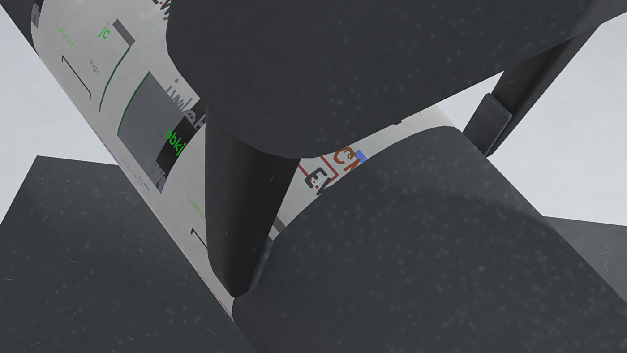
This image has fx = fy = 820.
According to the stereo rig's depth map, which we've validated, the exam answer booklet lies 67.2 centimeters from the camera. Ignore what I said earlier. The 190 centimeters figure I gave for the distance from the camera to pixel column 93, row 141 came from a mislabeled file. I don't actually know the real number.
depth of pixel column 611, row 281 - 54.7 centimeters
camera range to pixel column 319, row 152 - 13.3 centimeters
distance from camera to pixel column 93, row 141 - 173.1 centimeters
